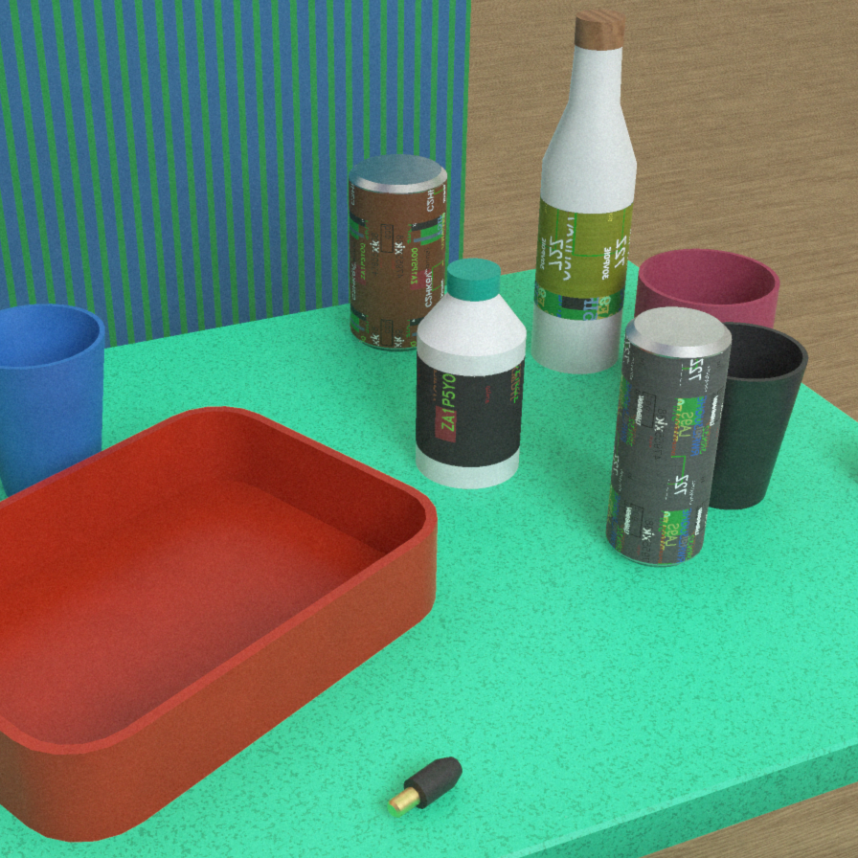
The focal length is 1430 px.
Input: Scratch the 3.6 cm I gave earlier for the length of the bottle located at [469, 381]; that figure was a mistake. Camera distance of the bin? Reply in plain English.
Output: The z-distance from the camera to the bin is 73.3 cm.
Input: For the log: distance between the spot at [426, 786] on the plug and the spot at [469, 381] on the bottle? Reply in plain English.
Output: The Euclidean distance from the spot at [426, 786] on the plug to the spot at [469, 381] on the bottle measures 26.3 cm.
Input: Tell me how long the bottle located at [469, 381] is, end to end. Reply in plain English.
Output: The true length of the bottle located at [469, 381], not its pixel size, is 13.4 cm.
